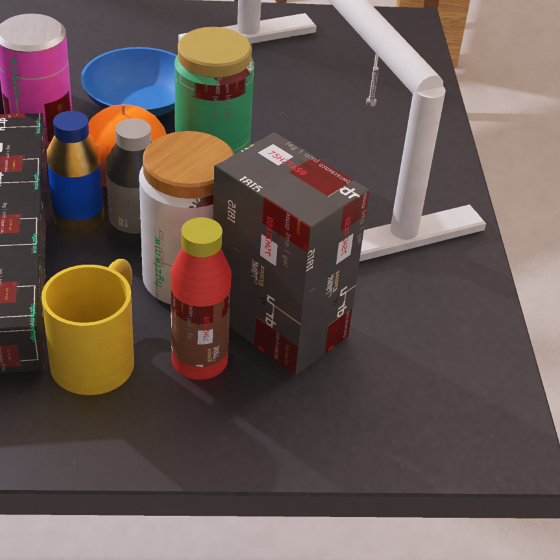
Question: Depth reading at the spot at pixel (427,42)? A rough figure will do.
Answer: 129 cm

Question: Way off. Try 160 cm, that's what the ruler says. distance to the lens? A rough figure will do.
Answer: 160 cm

